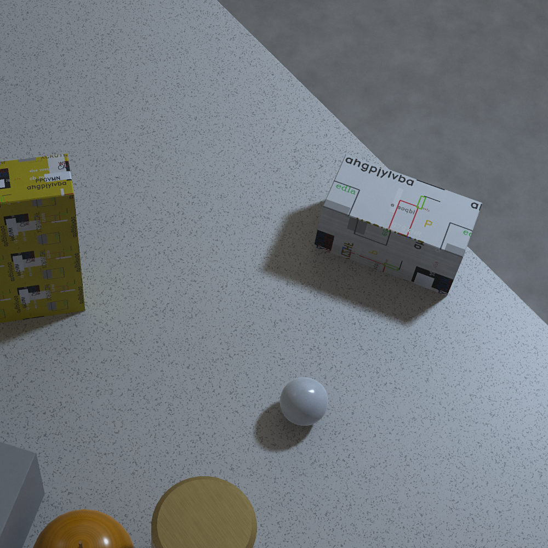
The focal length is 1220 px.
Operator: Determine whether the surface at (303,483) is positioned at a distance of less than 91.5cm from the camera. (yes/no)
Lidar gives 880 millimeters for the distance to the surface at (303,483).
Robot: Yes
